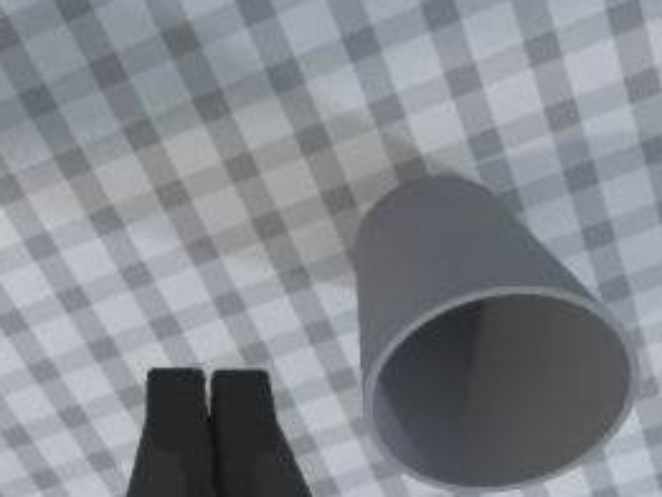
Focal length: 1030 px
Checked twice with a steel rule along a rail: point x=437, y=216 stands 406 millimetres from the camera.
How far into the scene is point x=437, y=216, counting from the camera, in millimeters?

It's 406 millimetres away.

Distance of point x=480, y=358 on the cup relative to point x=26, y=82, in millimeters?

I get 215 millimetres.

